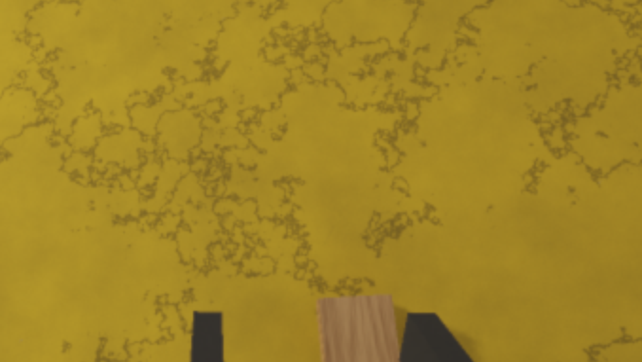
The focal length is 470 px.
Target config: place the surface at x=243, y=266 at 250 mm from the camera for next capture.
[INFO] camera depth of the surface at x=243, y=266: 281 mm
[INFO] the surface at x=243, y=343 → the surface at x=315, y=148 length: 127 mm
